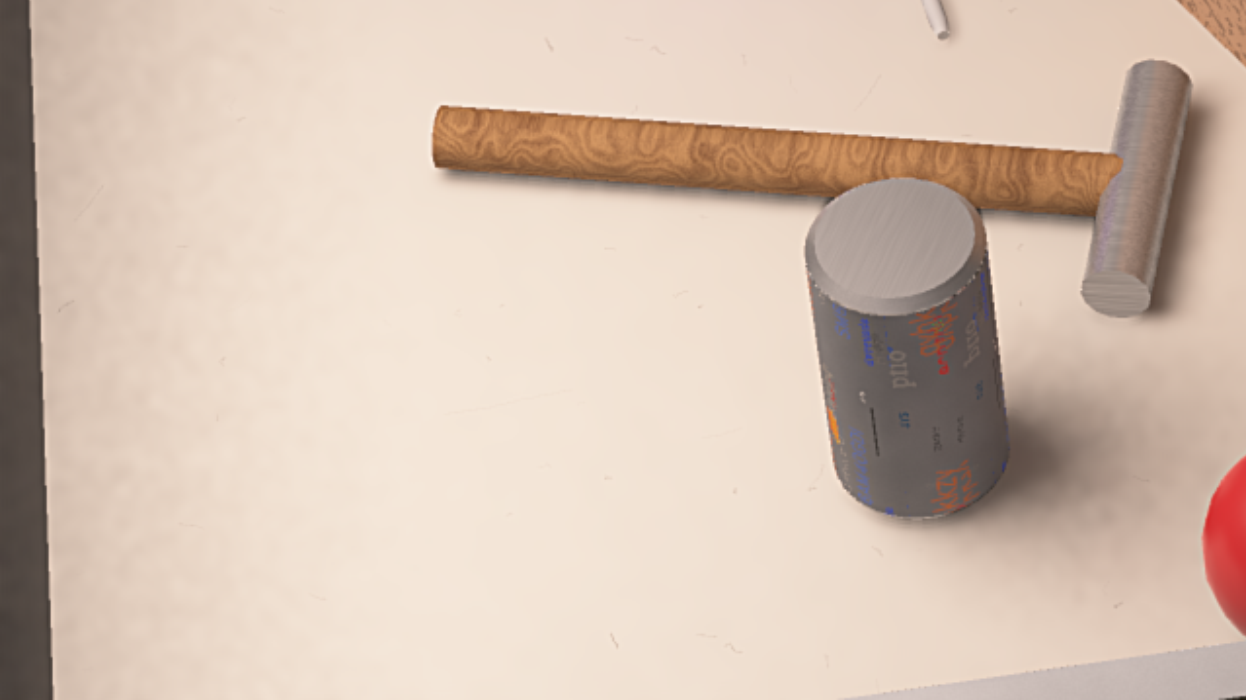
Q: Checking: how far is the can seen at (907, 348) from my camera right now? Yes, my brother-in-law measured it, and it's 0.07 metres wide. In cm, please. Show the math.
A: Physical size ≈ 7.0 cm (given)
Edges: (820, 358), (998, 338)
Apparent size = √((998 - 820)² + (358 - 338)²) = 179 px
Focal length ≈ 6820 px
Depth = focal length · physical size / apparent size = 6820 · 7.0 / 179 = 266.7 cm
